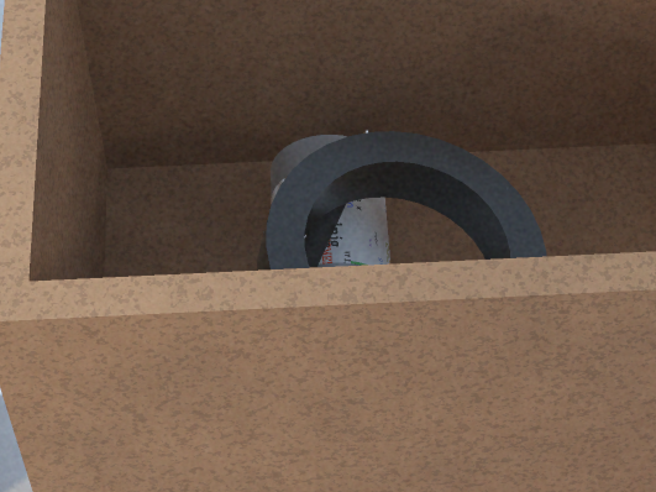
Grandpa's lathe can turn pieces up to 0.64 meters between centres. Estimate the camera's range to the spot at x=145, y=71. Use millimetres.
712
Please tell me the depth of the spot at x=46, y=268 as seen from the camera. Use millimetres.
563
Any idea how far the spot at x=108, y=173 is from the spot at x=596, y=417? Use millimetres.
269
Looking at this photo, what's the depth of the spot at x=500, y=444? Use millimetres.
591
